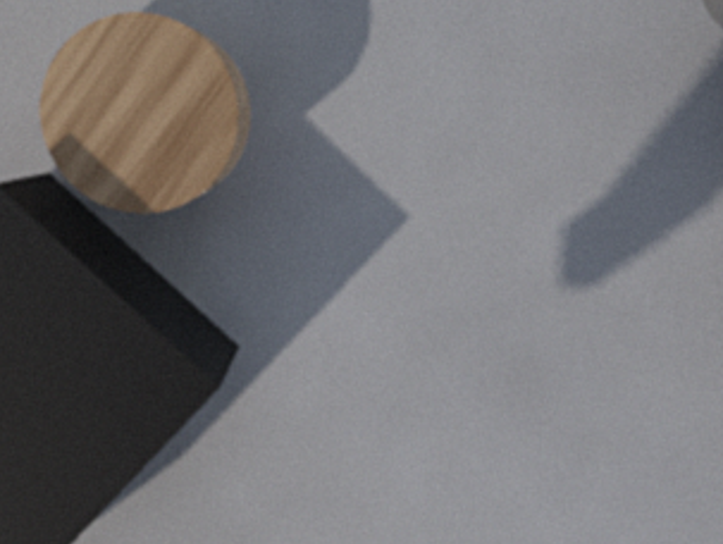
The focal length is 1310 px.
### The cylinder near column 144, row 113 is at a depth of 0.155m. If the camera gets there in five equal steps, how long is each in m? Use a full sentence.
Going by the figure you gave, it's 0.031m.

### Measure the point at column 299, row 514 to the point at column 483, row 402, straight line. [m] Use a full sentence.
The distance from the point at column 299, row 514 to the point at column 483, row 402 is 0.03m.

